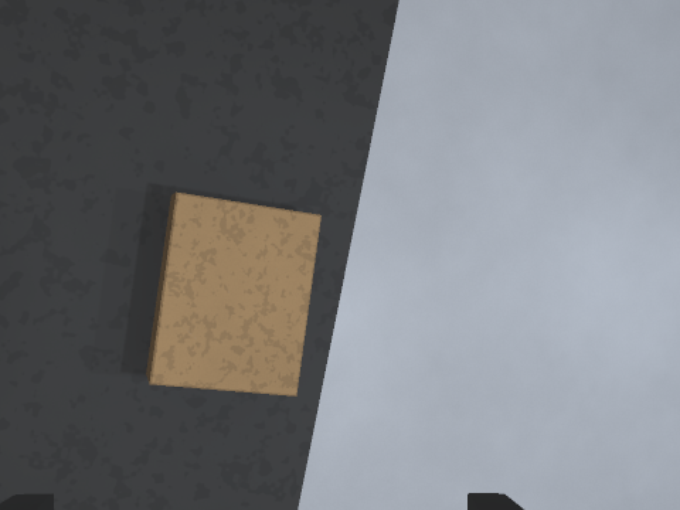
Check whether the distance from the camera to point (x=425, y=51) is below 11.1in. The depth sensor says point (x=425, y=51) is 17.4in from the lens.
No
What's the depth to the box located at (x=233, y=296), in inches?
14.9
